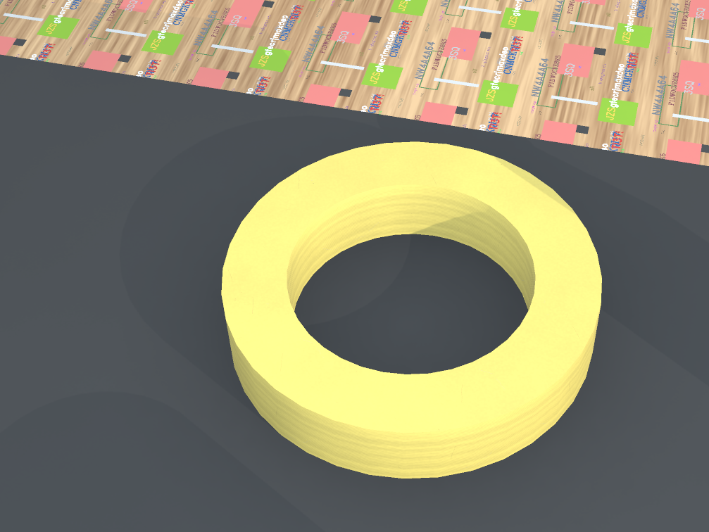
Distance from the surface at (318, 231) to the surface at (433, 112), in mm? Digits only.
1228

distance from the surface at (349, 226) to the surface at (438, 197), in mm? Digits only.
31

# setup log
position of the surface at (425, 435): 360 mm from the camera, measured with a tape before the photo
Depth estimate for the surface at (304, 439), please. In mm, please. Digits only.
379

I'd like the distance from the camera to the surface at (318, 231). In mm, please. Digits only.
418

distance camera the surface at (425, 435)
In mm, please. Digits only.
360

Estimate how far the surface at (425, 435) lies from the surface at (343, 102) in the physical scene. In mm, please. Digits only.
1309

